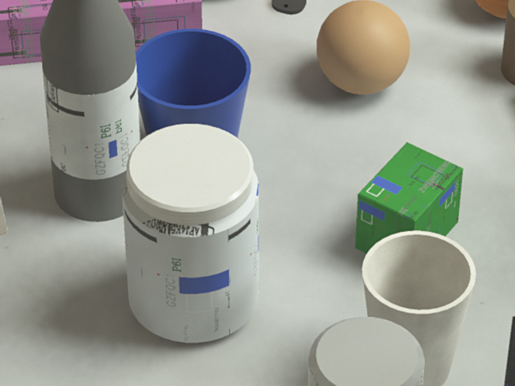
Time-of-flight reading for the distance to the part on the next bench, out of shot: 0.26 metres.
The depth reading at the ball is 1.6 metres.
